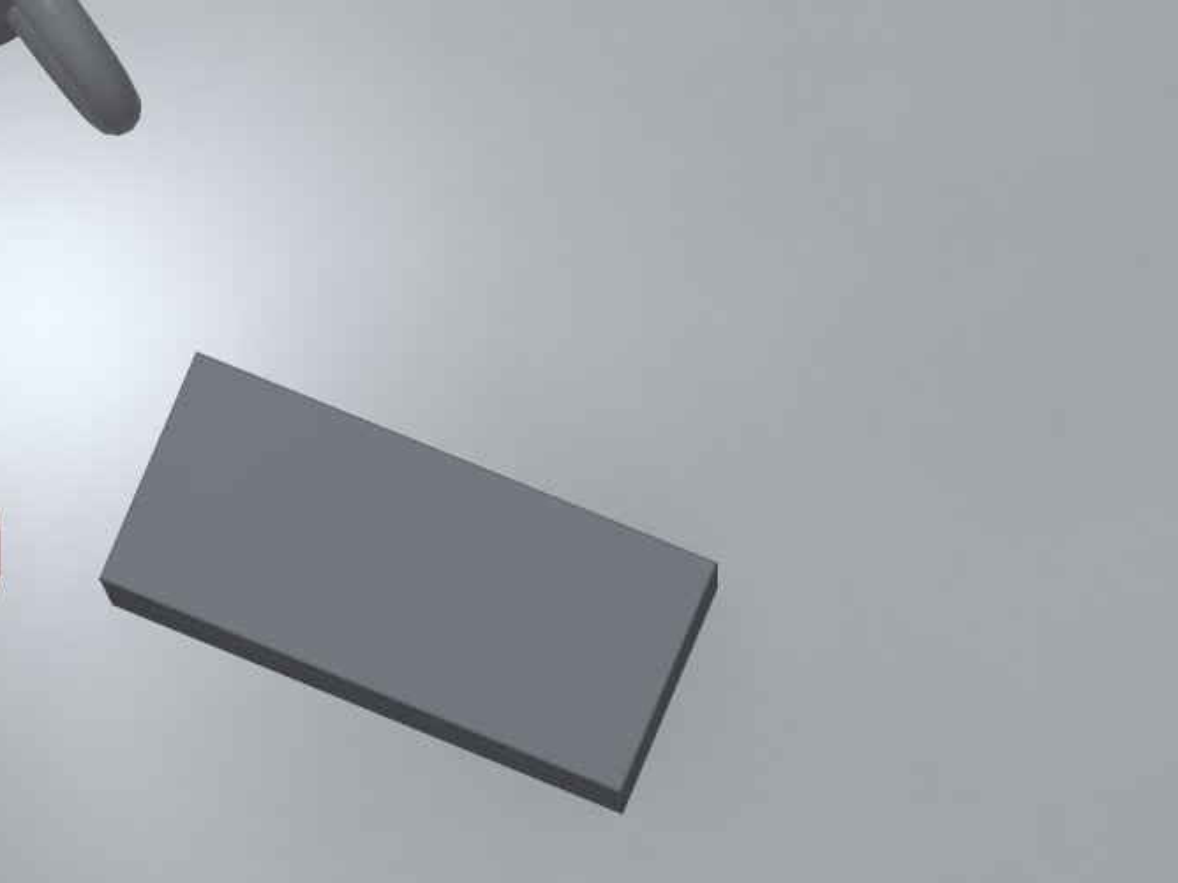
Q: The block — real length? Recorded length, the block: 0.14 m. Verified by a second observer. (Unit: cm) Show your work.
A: Actual span = 14.0 cm (as stated)
No estimate is needed, so the answer is 14.0 cm.
